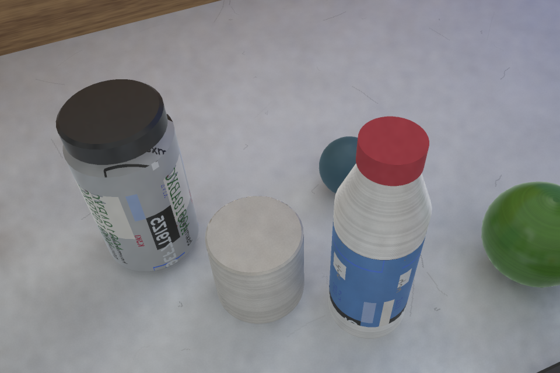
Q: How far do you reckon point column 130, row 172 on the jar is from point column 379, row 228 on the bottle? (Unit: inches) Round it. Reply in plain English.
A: I get 5 inches.
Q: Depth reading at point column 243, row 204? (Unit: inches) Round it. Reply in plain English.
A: Its depth is about 12 inches.
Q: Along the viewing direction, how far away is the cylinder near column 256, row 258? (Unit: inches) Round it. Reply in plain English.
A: The camera is 11 inches from the cylinder near column 256, row 258.
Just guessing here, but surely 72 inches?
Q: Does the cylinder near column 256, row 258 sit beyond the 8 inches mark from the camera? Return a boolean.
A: true
